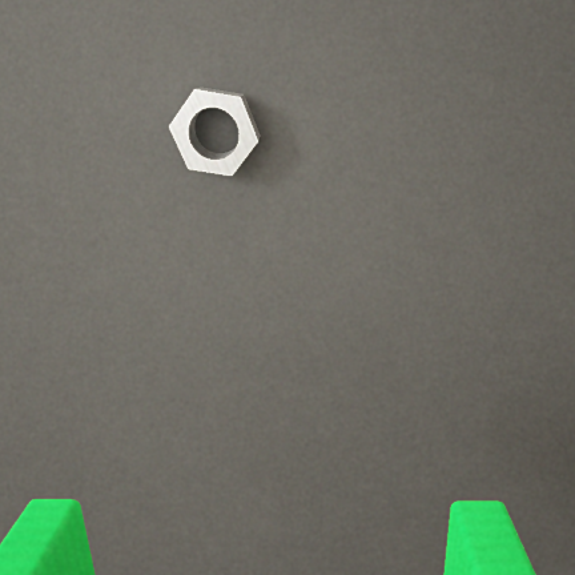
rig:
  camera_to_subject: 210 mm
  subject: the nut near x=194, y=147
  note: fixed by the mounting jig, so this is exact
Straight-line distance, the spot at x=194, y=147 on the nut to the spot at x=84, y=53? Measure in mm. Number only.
54

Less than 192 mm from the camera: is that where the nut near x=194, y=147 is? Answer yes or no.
No

